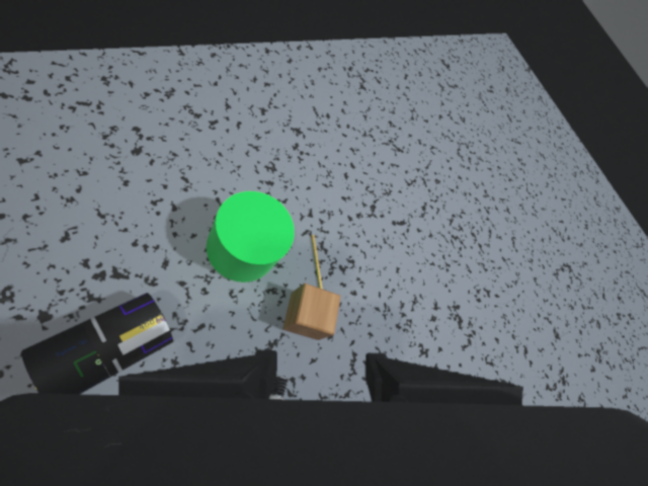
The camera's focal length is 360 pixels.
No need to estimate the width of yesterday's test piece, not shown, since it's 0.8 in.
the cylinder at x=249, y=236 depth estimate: 9 in
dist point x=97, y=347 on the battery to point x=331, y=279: 6.4 in
